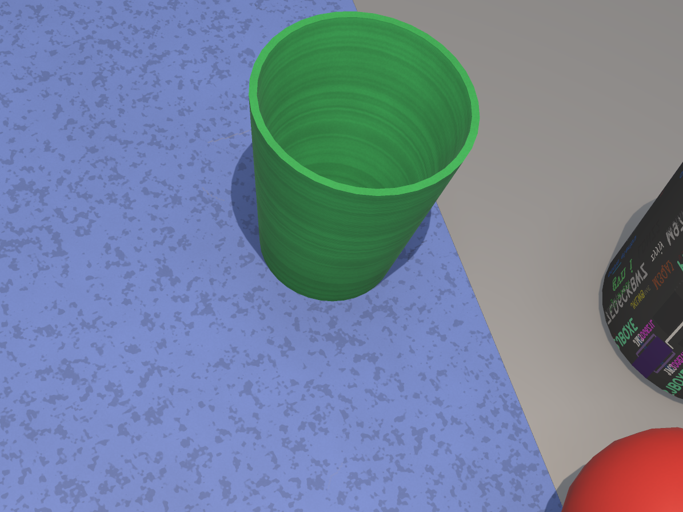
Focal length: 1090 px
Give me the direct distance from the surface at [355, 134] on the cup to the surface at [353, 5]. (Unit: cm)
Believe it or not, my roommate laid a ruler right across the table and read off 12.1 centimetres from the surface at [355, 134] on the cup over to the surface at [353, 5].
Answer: 12.1
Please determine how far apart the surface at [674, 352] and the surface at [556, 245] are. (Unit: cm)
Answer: 8.2
